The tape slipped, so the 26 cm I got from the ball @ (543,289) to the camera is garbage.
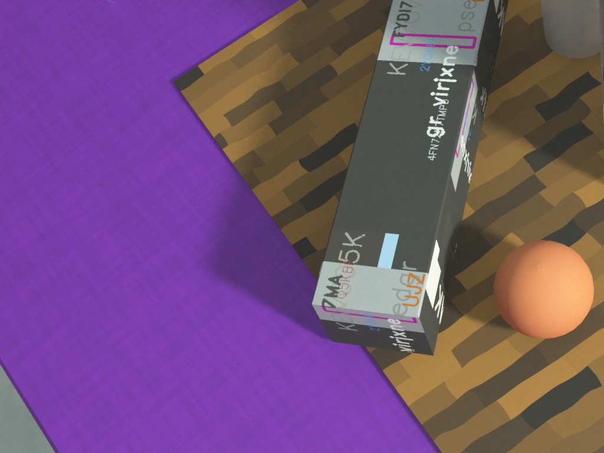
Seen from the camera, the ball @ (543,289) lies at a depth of 44.5 cm.
